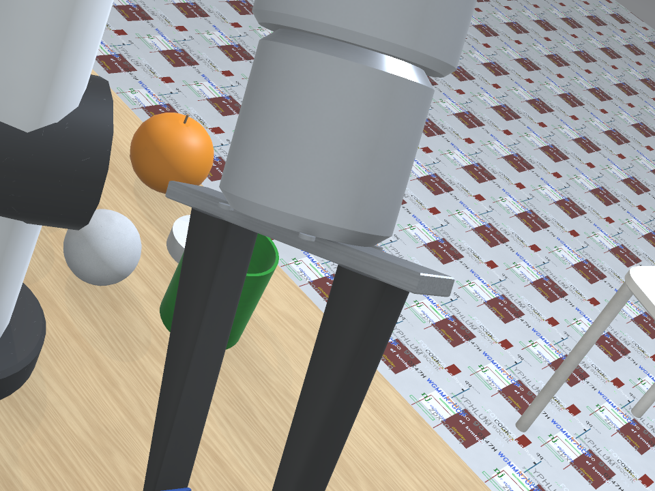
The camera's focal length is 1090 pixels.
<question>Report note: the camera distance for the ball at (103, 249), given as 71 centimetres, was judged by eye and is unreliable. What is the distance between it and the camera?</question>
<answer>91.2 centimetres</answer>
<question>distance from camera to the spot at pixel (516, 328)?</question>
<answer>263.4 centimetres</answer>
